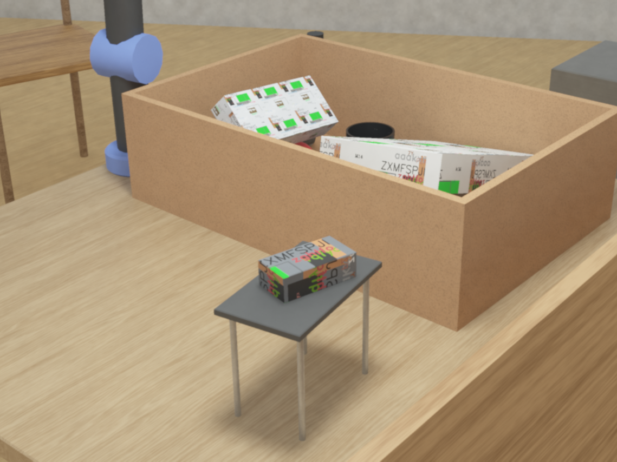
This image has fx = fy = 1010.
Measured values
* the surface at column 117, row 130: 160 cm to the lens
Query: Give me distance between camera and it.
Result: 160 cm.
